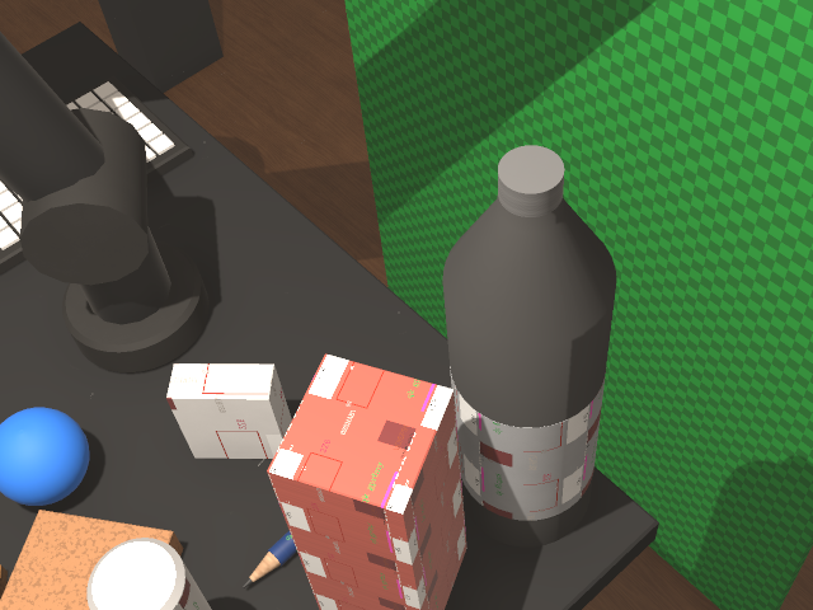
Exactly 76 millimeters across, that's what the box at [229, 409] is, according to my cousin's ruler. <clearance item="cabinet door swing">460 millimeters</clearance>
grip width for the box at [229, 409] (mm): 76
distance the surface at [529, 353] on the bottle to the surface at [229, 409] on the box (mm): 250
